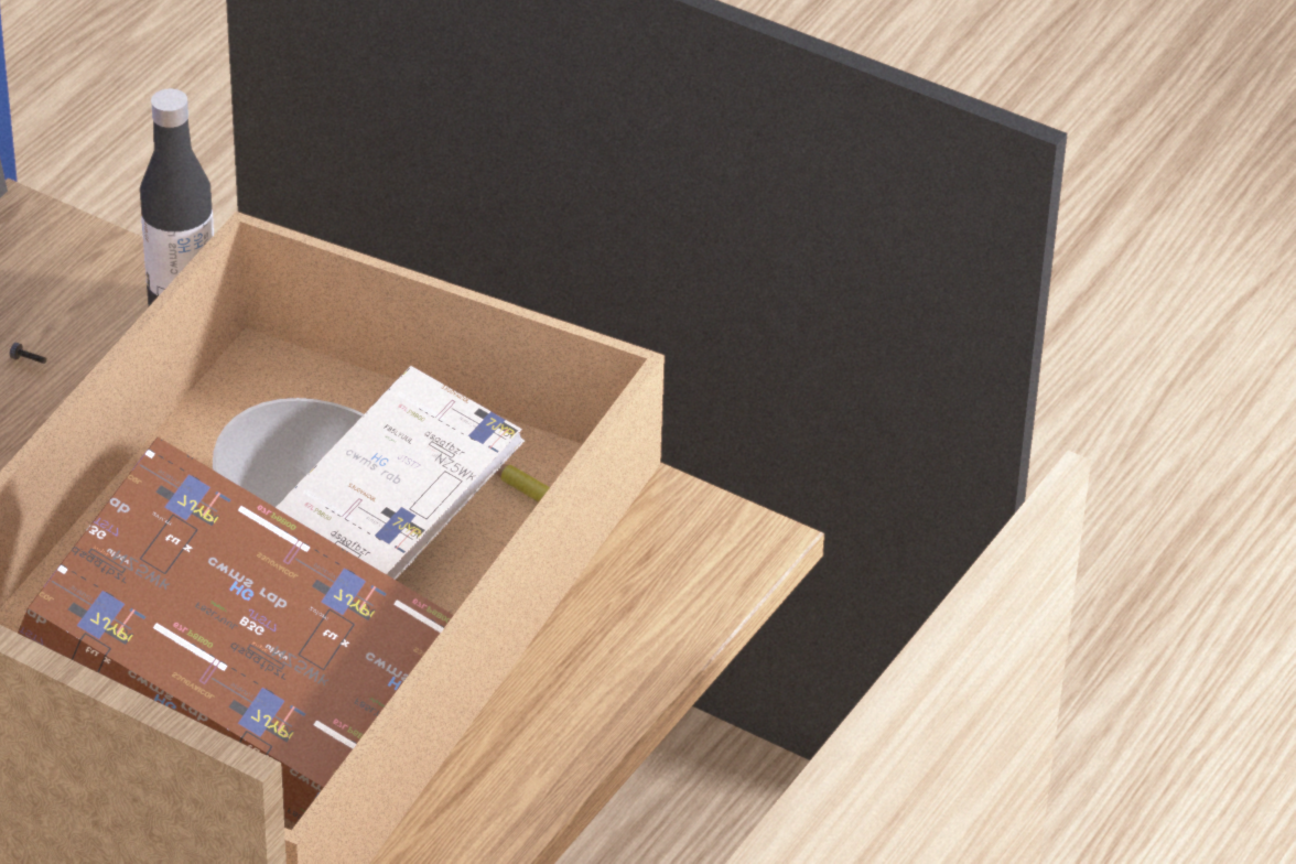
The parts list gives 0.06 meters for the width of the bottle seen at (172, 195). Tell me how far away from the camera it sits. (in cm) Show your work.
Physical span = 6.0 cm (from the question)
Edge pixels: (140, 199), (210, 194)
Span in the image = √((210 - 140)² + (199 - 194)²) = 70 px
Focal length ≈ 4150 px
Depth = focal length × physical span / span in the image = 4150 × 6.0 / 70 = 355.7 cm
